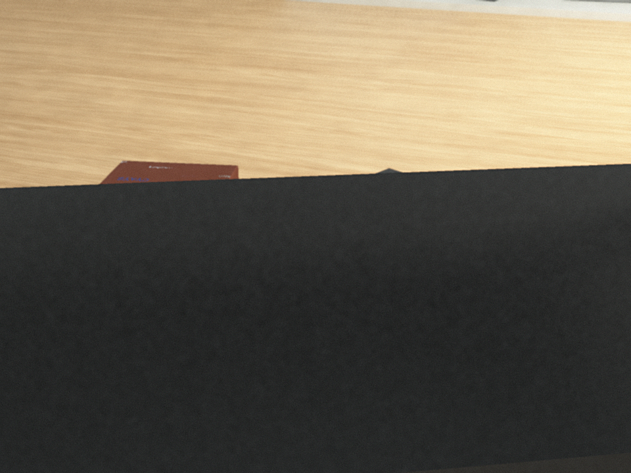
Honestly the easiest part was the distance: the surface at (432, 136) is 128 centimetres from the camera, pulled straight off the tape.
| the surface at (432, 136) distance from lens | 128 centimetres |
